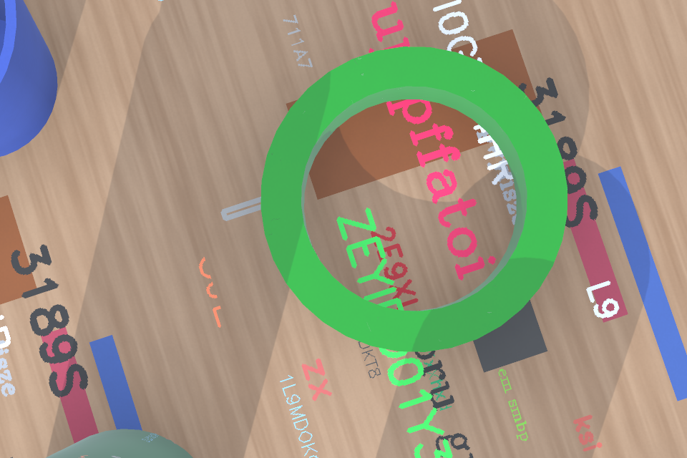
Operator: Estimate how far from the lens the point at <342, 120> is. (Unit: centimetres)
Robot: around 39.9 cm
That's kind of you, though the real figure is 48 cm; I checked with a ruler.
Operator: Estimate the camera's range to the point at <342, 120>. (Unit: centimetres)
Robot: 48 cm
